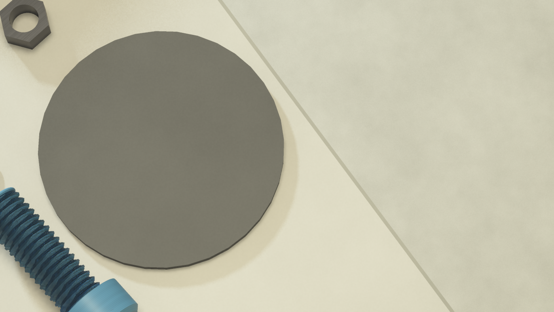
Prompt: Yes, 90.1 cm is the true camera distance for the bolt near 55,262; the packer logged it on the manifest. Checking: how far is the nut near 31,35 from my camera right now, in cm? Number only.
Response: 95.4

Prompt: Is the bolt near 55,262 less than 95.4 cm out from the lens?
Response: Yes

